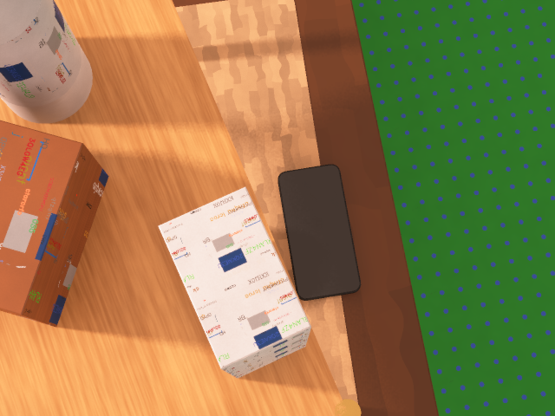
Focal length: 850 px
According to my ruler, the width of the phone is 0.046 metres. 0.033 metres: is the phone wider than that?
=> yes
